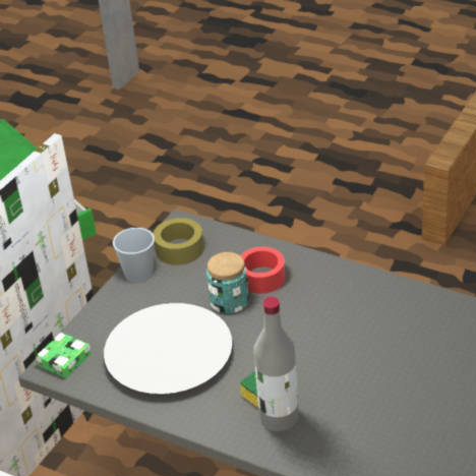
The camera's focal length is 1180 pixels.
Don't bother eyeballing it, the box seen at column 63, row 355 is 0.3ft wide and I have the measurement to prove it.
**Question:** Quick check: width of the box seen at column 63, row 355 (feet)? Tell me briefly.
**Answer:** 0.3ft, as you mentioned.

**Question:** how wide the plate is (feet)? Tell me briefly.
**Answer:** 0.9ft wide.

